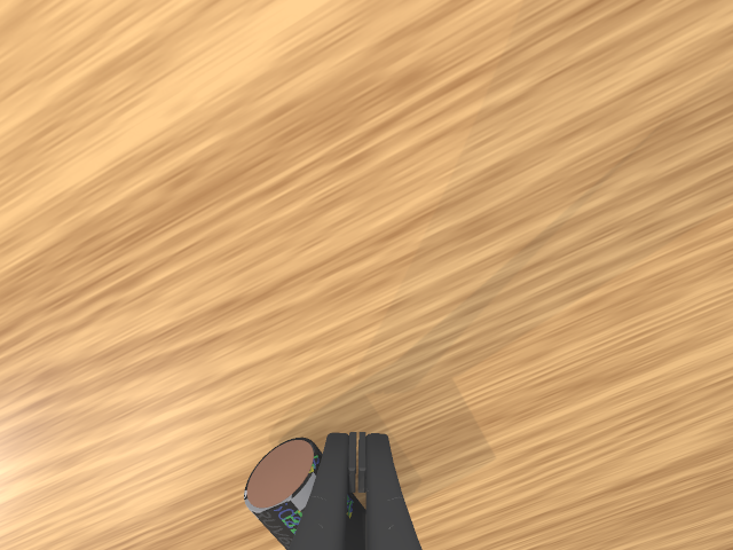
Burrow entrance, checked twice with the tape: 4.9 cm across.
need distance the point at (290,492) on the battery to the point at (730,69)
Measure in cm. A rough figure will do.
16
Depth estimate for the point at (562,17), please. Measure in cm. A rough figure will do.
10
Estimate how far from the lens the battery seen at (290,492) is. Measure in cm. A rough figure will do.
13
